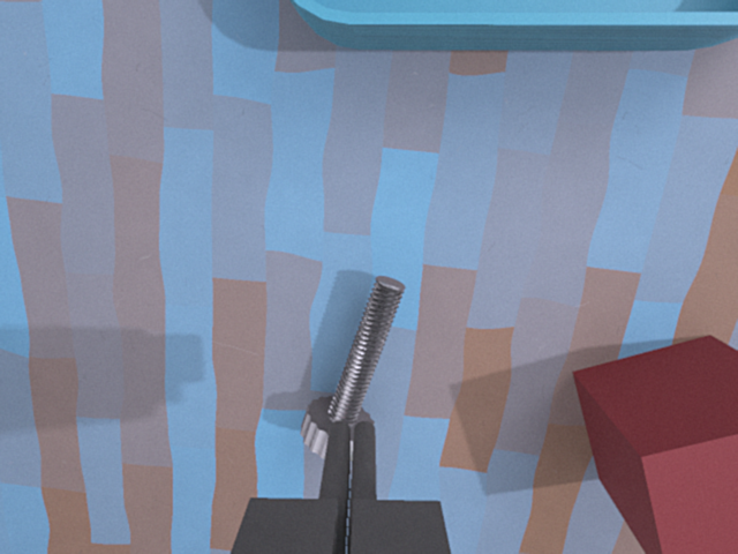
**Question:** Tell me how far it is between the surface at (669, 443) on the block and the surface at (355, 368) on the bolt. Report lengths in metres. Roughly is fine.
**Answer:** 0.1 m.

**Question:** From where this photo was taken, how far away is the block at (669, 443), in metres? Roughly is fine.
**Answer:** 0.14 m.

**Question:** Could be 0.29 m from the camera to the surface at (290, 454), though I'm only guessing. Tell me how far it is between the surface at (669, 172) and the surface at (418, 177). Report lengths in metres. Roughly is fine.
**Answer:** 0.09 m.

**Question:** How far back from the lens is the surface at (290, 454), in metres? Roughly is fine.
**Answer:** 0.21 m.

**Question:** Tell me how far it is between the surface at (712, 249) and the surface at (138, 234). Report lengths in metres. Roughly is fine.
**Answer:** 0.22 m.

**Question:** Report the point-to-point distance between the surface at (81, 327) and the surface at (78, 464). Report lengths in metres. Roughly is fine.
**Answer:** 0.07 m.

